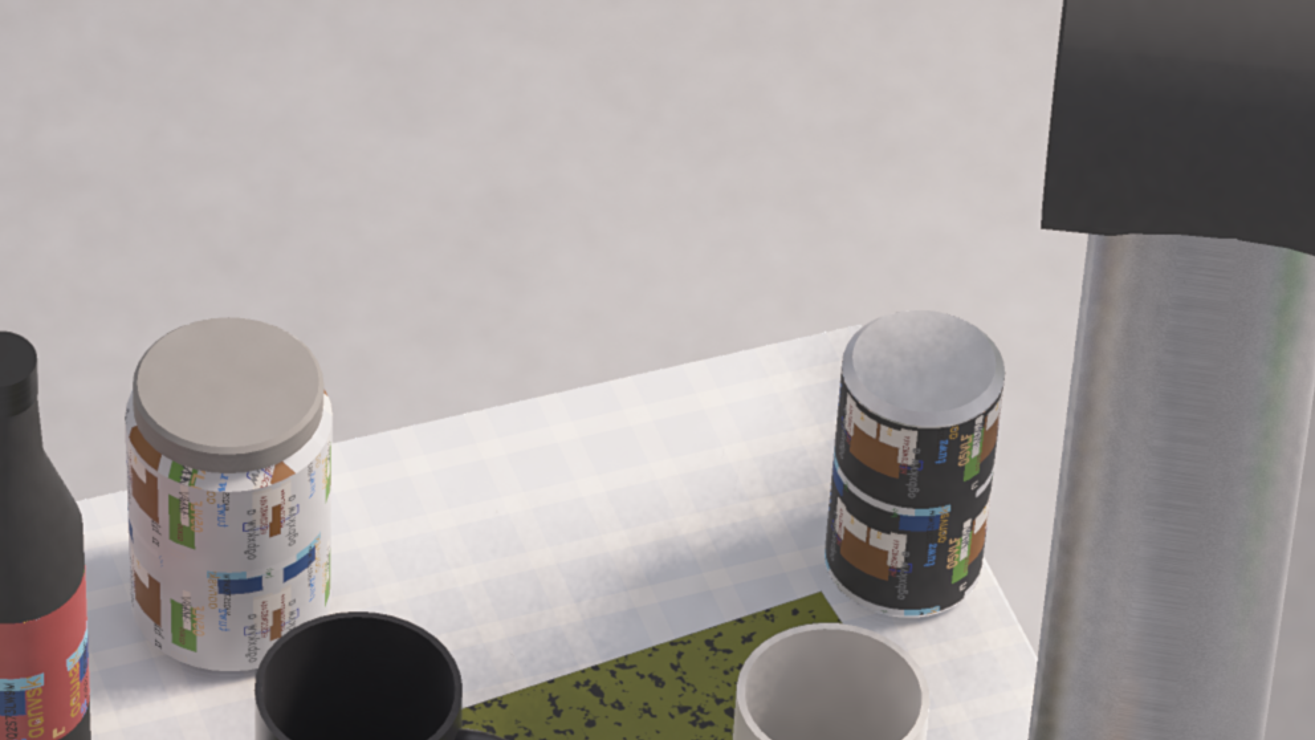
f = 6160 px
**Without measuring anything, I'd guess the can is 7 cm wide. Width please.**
6 cm.

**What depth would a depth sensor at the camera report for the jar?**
244 cm.

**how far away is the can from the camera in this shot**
248 cm.

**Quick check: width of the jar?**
8 cm.

